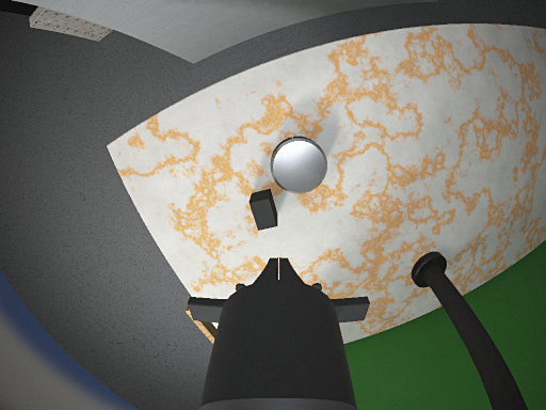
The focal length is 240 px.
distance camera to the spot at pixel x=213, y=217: 42.2cm
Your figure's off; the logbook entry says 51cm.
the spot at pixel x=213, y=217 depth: 51cm
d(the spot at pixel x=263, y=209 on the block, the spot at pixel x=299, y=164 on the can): 10.3cm
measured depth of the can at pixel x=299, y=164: 42.1cm
